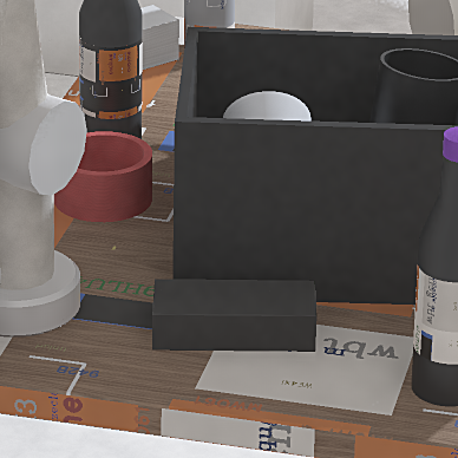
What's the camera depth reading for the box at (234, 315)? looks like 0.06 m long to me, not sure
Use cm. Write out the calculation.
Actual span ≈ 13.5 cm
Endpoints: (152, 314), (315, 316)
Span in the image = √((315 - 152)² + (316 - 314)²) = 163 px
Focal length ≈ 2530 px
Distance from the camera = focal length · actual span / span in the image = 2530 · 13.5 / 163 = 209.5 cm
